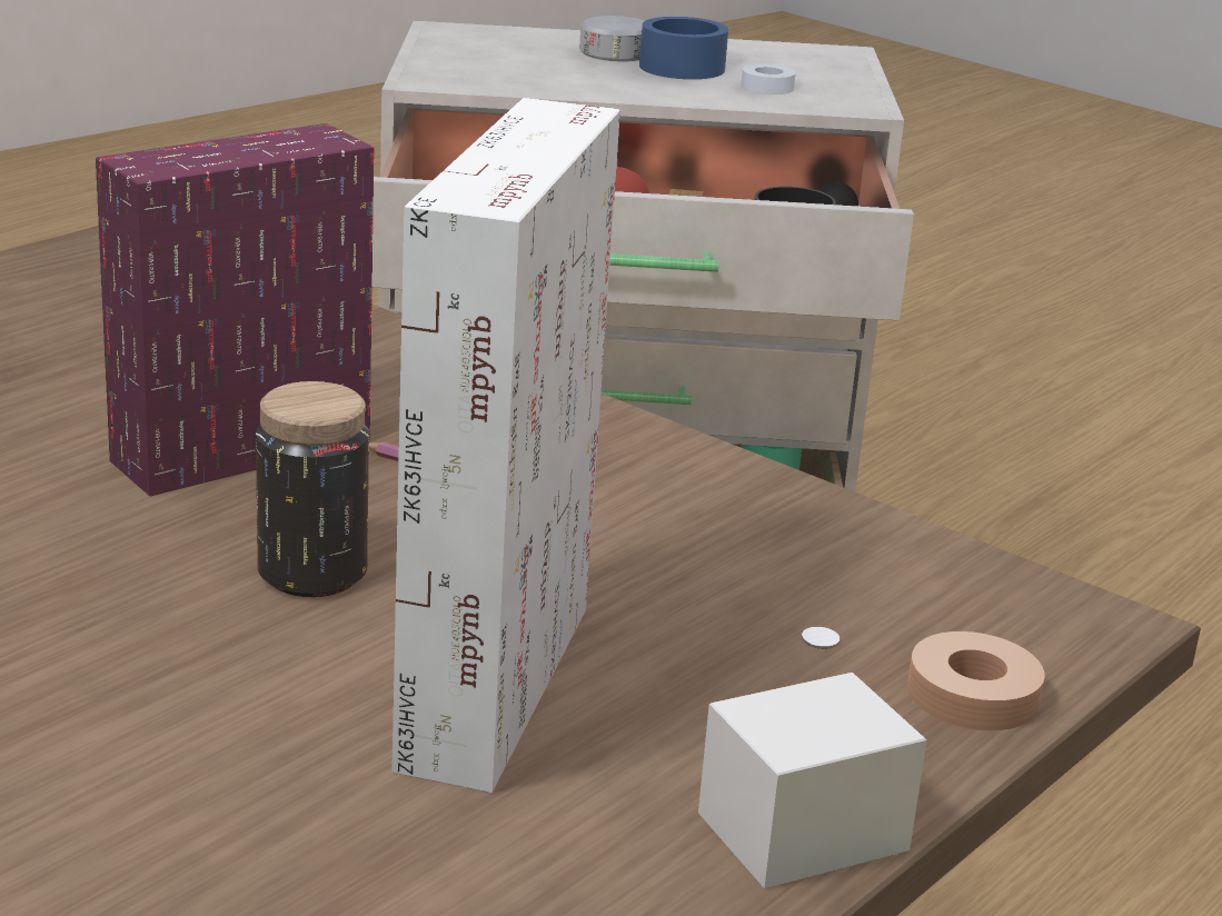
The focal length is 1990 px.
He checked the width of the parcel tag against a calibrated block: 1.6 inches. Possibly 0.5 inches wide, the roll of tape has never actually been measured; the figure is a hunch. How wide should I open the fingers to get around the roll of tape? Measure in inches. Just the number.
2.7

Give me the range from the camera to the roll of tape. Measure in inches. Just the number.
42

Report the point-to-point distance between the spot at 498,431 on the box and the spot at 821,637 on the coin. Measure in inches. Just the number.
12.5

